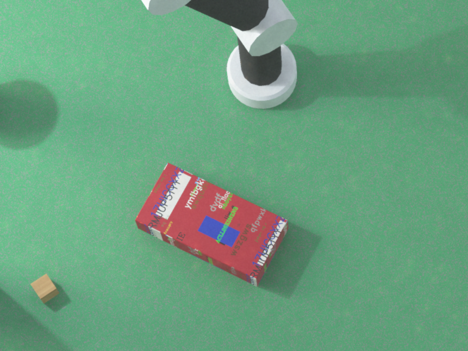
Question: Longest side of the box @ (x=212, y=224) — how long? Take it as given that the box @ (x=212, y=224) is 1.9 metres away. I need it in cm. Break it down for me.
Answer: Distance = 190.0 cm (given)
Edges: (150, 193), (274, 254)
Apparent span = √((274 - 150)² + (254 - 193)²) = 138 px
Focal length ≈ 1490 px
Actual span = distance × apparent span / focal length = 190.0 × 138 / 1490 = 17.6 cm
